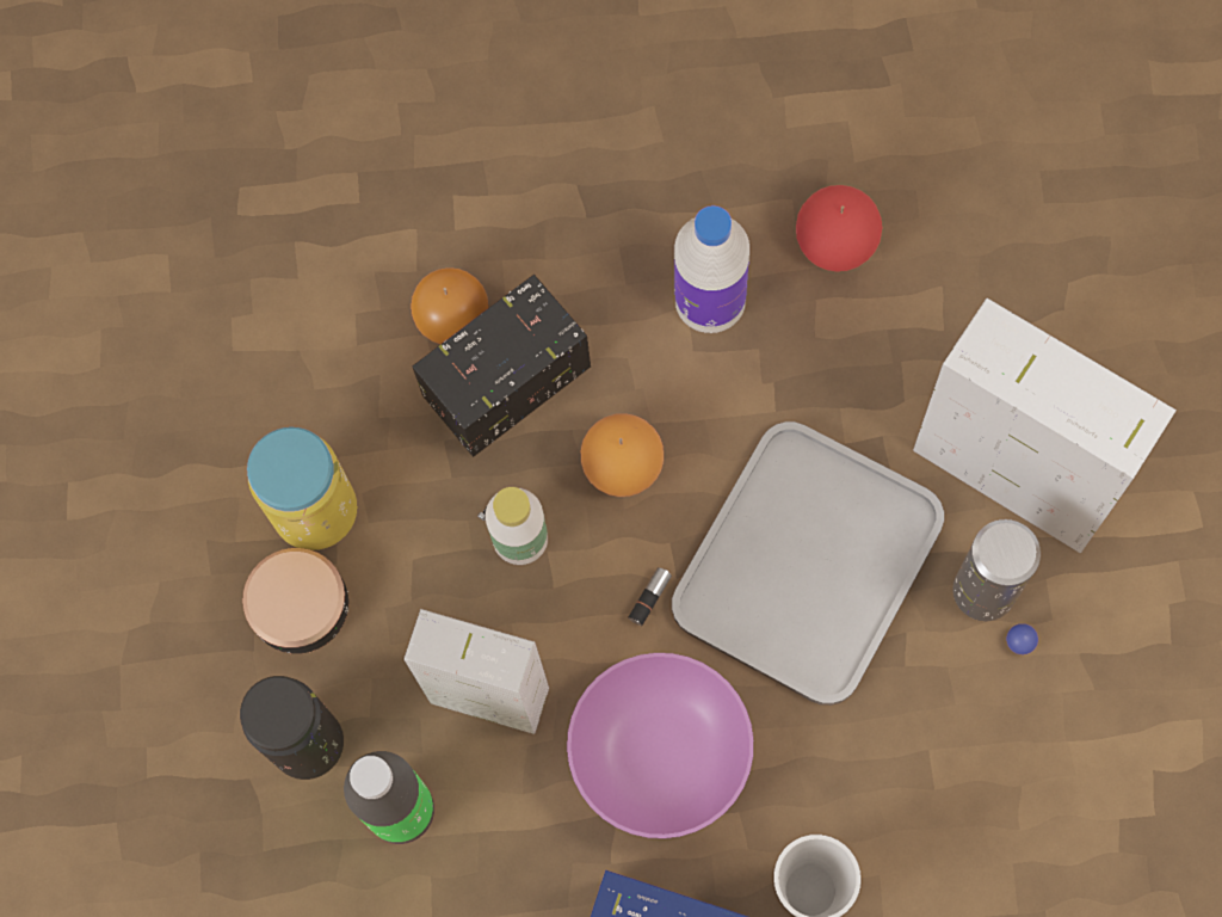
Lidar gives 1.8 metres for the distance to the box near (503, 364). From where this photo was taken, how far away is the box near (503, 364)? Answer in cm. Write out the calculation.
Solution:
Depth: about 180.0 cm (given)
There's nothing to calculate: the depth is 180.0 cm.
